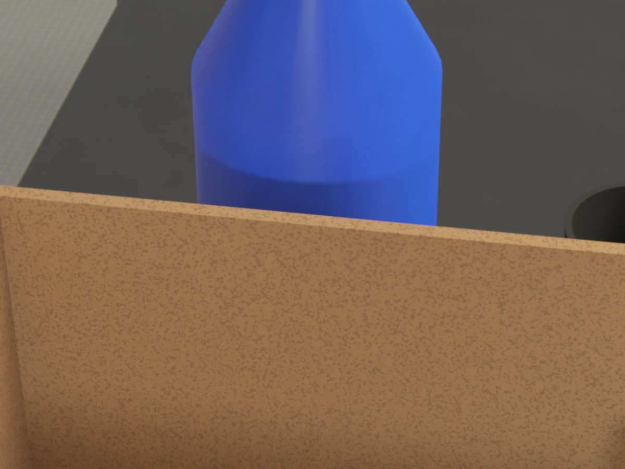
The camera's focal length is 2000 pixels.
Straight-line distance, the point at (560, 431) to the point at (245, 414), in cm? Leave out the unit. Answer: 11
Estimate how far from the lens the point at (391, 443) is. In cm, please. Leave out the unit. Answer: 70.2
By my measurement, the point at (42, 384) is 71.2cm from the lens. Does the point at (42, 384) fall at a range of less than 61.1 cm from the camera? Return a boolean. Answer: False
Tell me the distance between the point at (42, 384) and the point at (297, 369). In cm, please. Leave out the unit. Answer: 9.4
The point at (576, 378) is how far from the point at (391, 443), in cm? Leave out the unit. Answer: 7.3
